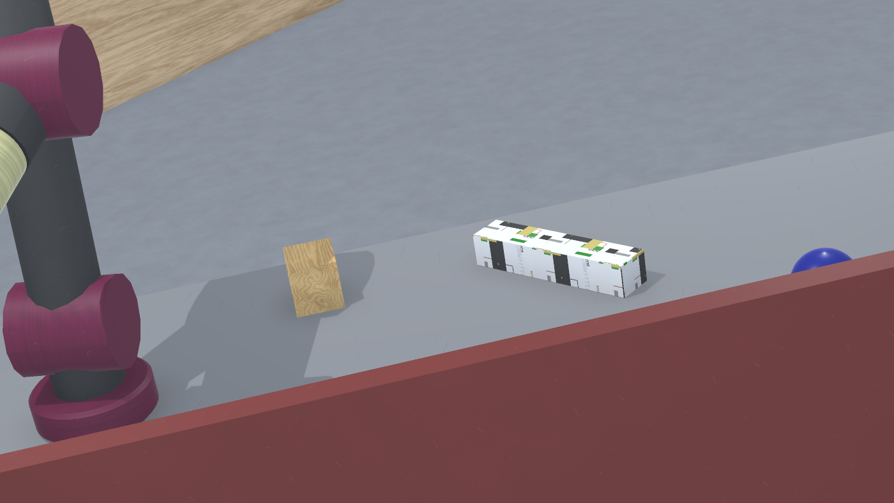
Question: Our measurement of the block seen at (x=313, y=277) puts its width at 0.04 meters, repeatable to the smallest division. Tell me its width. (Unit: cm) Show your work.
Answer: True span = 4.0 cm (from the question)
No estimate is needed, so the answer is 4.0 cm.
